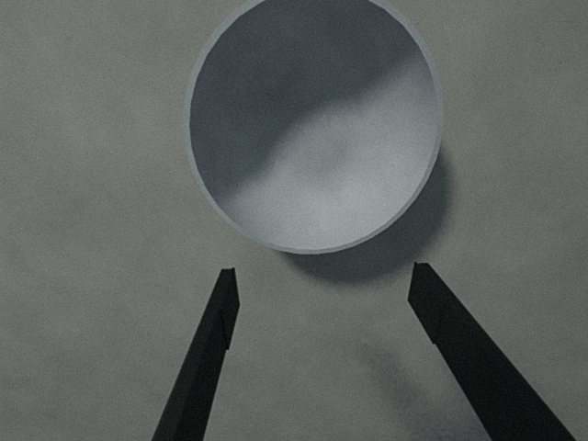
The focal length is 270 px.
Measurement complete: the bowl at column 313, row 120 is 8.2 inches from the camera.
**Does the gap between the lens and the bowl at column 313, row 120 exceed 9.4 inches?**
no

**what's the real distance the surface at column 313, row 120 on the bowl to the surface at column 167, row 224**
6.2 inches

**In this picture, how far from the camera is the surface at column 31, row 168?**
8.7 inches

